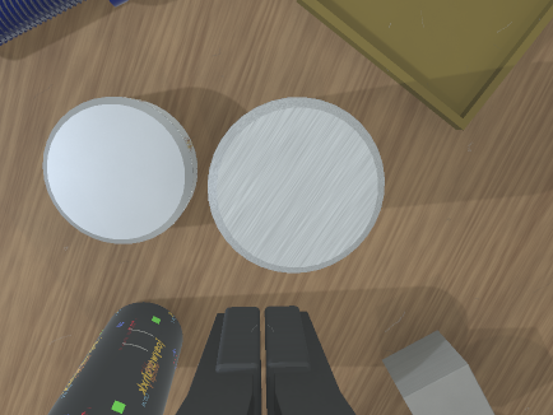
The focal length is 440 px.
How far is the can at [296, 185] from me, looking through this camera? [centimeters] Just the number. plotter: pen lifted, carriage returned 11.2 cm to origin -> 17.9
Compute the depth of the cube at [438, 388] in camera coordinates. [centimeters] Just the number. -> 27.7
